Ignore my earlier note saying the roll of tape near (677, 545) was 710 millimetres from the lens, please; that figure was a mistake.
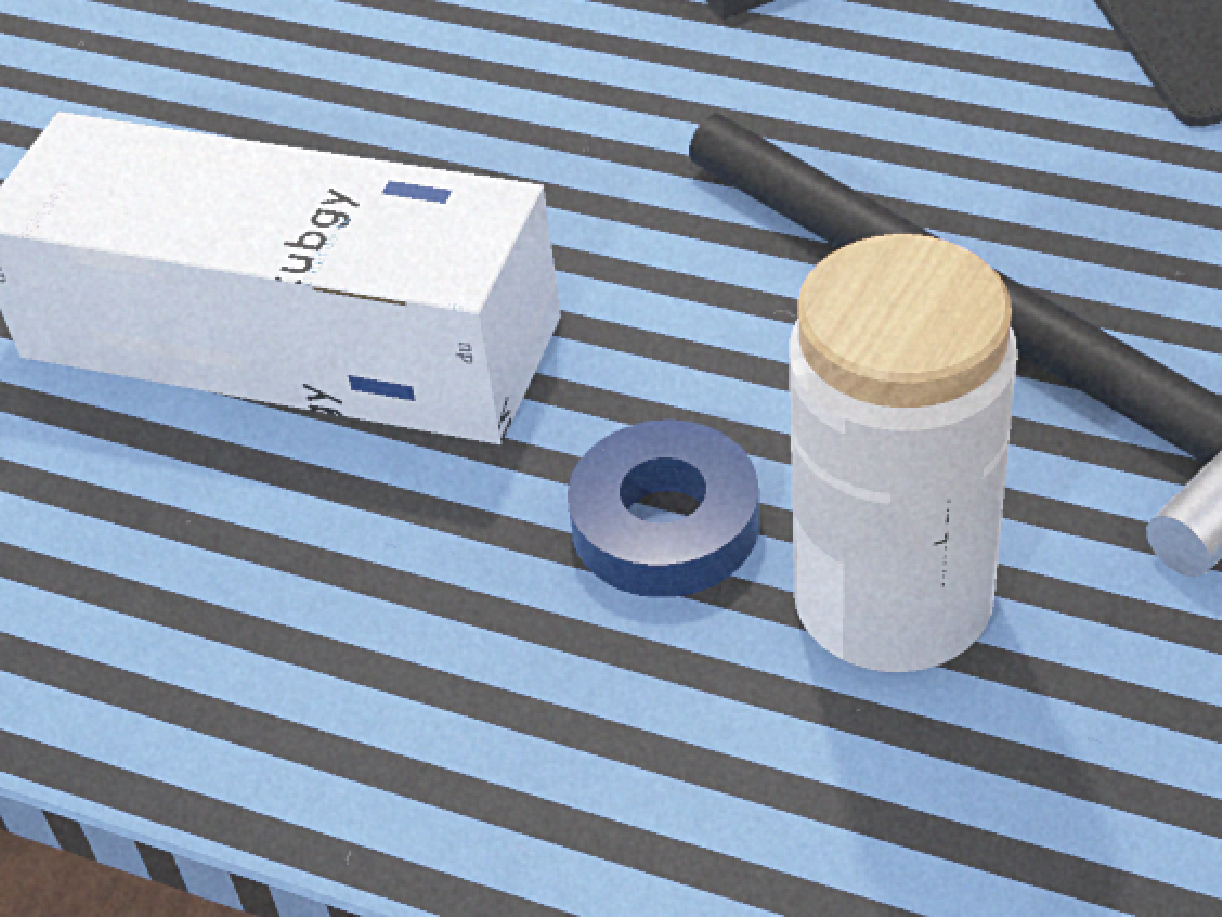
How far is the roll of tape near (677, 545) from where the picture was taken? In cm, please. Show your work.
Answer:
True size ≈ 6.9 cm
Edges: (570, 509), (759, 509)
Size in pixels = 759 - 570 = 189 px
Focal length ≈ 2050 px
Depth = focal length × true size / size in pixels = 2050 × 6.9 / 189 = 74.8 cm
